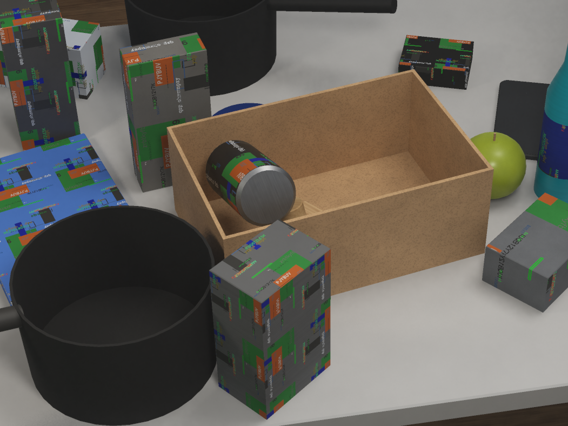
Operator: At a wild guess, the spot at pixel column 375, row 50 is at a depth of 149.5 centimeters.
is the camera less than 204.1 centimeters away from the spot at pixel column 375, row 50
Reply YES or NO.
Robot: YES
